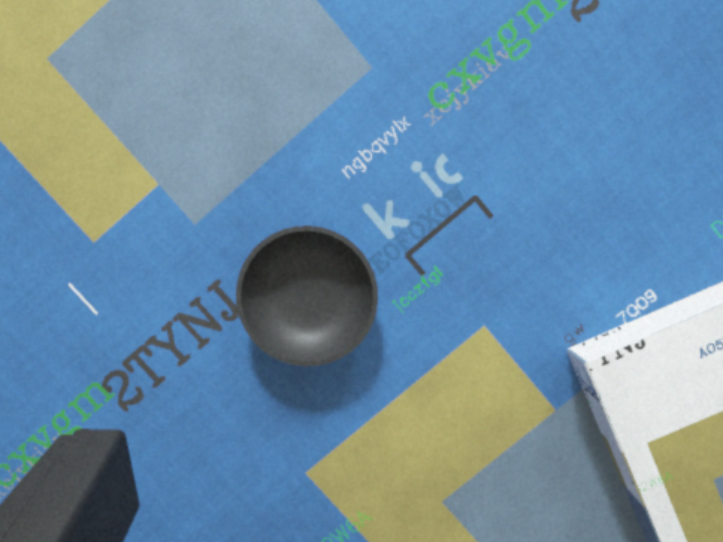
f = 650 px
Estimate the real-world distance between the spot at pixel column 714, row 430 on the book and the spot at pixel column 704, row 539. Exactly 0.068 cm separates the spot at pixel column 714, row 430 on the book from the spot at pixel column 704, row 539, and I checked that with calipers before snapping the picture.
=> About 0.068 meters, going by the photo. Is 0.068 cm a typo?
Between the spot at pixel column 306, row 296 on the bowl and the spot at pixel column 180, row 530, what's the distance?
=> 0.177 meters.
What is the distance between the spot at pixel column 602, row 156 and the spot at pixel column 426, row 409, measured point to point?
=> 0.19 meters.
